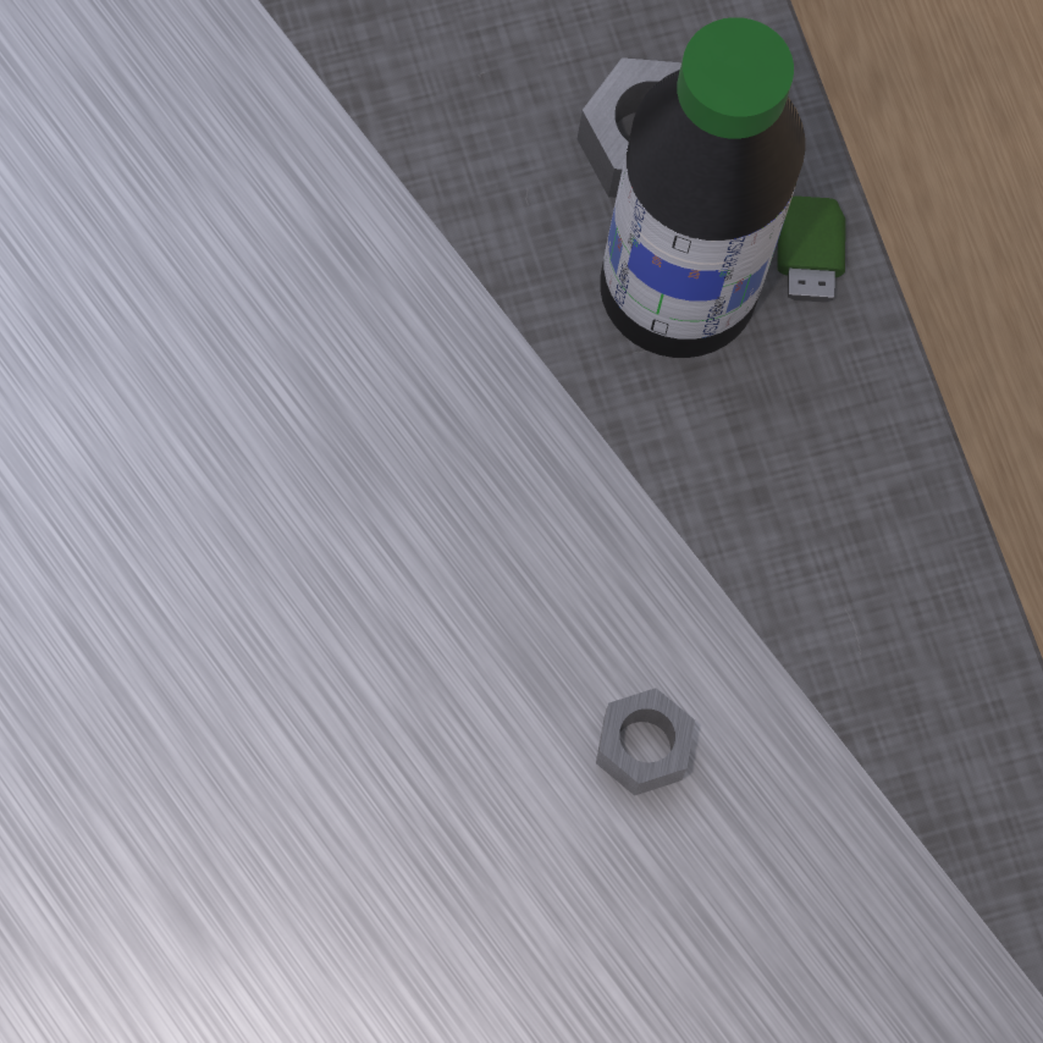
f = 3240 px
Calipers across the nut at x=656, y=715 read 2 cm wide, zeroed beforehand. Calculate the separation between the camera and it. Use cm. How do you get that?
True span = 2.0 cm (from the question)
Edges: (600, 734), (689, 749)
Span in pixels = √((689 − 600)² + (749 − 734)²) = 90 px
Distance from the camera = focal length × true span / span in pixels = 3240 × 2.0 / 90 = 72.0 cm
